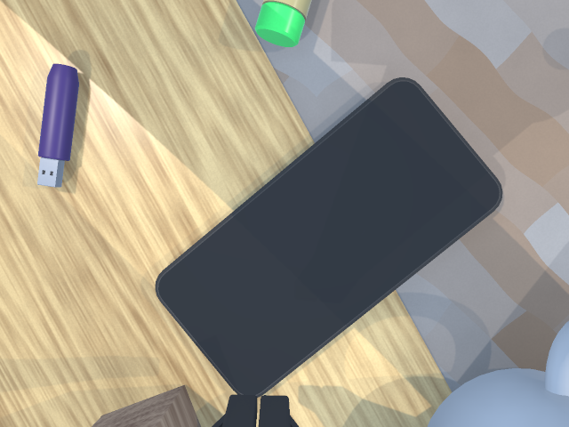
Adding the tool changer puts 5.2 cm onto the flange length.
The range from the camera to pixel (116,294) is 20.6 cm.
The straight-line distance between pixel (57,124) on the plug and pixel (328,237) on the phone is 12.5 cm.
